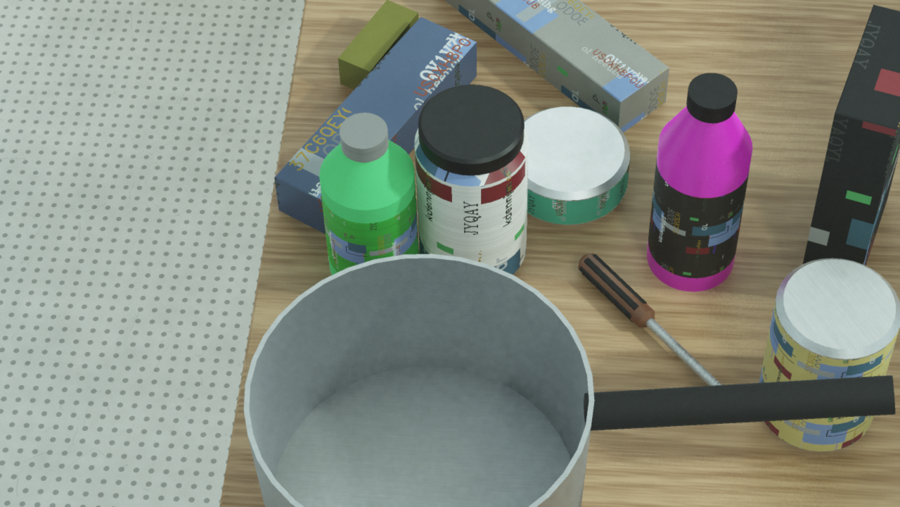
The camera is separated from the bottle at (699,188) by 117.6 cm.
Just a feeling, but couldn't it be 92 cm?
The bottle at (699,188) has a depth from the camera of 117.6 cm.
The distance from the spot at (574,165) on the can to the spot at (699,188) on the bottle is 13 cm.
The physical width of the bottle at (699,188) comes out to 5.7 cm.
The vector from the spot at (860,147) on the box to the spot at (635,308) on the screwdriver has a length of 18.8 cm.
